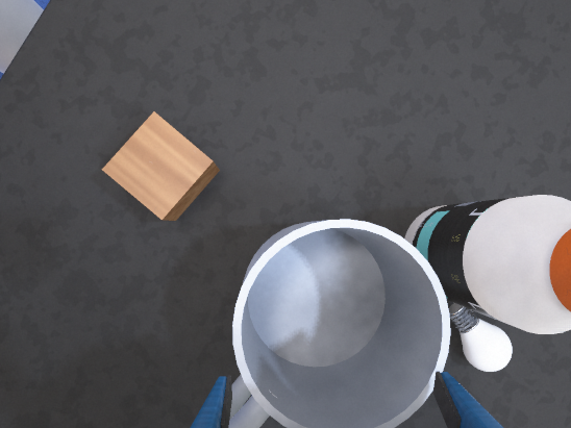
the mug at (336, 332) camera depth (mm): 249
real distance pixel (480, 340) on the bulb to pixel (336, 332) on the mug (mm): 72
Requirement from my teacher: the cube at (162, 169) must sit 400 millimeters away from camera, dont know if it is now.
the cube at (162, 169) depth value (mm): 215
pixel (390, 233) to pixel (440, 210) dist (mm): 72
